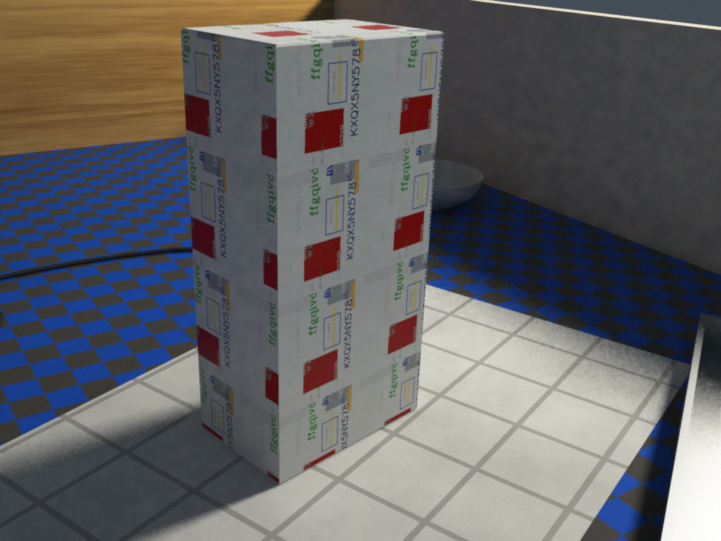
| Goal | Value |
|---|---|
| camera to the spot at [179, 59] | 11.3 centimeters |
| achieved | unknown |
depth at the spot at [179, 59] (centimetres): 86.8
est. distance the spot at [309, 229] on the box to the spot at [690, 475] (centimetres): 20.1
